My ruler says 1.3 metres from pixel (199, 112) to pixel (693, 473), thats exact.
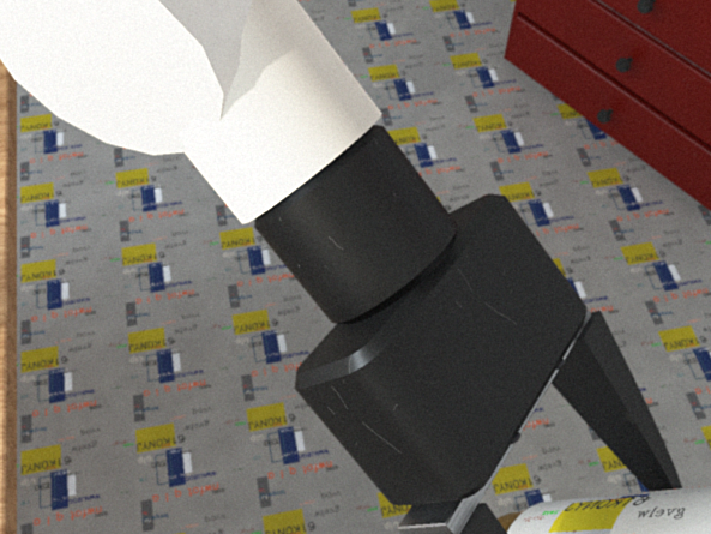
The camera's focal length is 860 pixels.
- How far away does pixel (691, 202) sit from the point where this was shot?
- ~1.622 metres
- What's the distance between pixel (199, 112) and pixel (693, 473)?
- 1.3 metres
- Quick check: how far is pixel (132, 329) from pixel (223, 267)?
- ~0.193 metres
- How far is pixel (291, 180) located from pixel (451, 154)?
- ~1.478 metres
